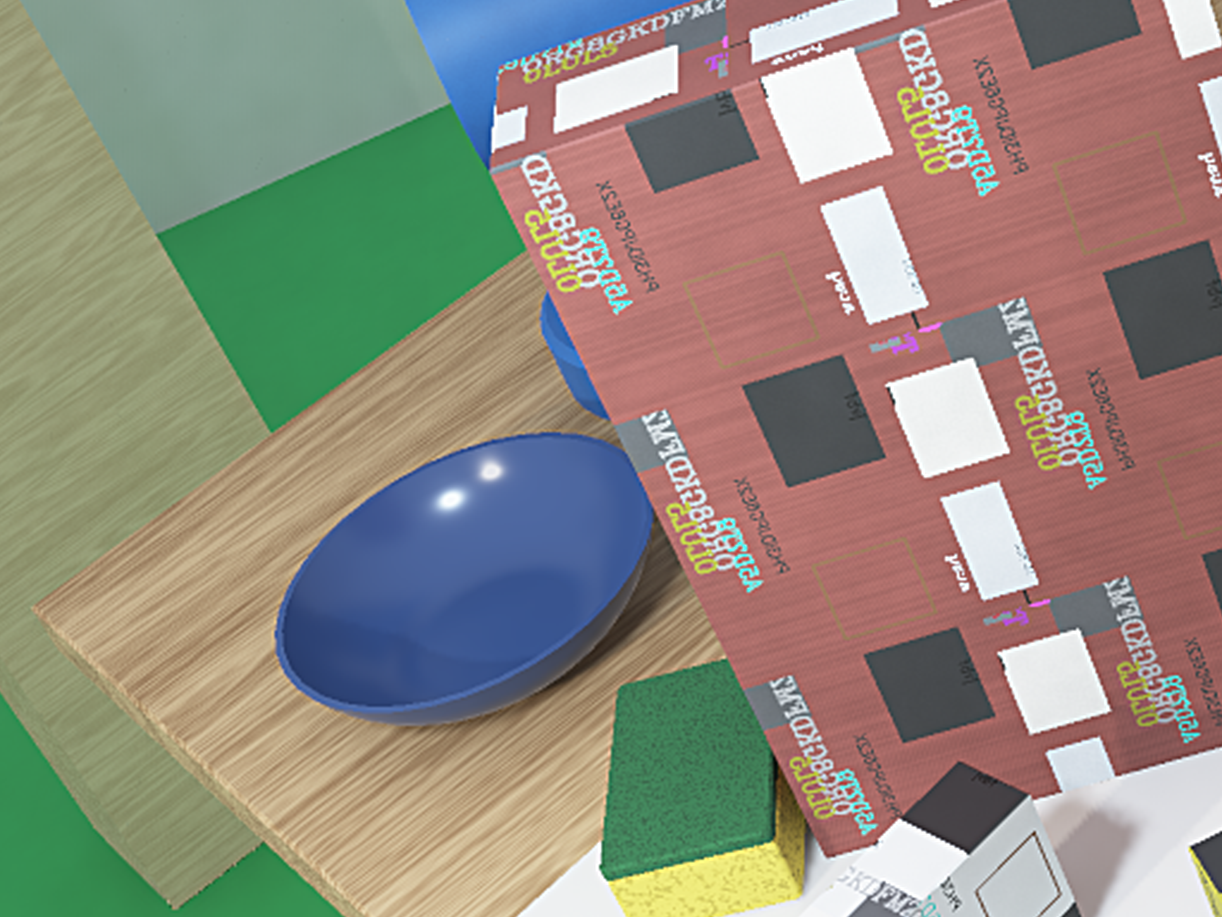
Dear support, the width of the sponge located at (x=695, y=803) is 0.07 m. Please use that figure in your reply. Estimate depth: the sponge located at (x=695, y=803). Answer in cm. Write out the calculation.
Real size ≈ 7.0 cm (as stated)
Endpoints: (604, 818), (782, 773)
Size in the image = sqrt((782 - 604)^2 + (818 - 773)^2) = 184 px
Focal length ≈ 3050 px
Distance = focal length * real size / size in the image = 3050 * 7.0 / 184 = 116.0 cm
